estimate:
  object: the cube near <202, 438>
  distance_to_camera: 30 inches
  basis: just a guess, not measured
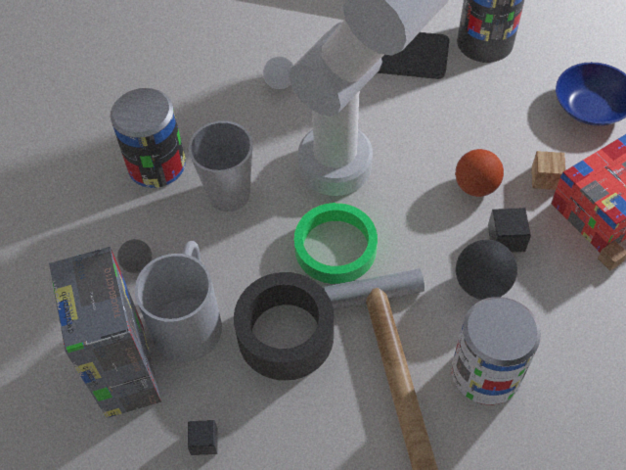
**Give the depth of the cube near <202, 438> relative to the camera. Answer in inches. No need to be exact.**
35 inches

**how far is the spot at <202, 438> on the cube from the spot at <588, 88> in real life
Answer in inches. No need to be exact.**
26 inches

